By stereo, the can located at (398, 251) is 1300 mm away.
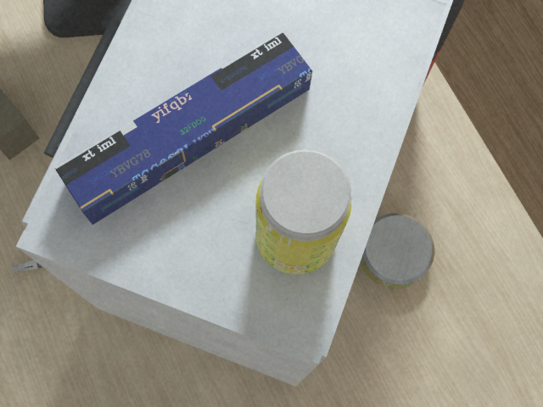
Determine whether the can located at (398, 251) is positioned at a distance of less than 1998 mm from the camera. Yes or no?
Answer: yes
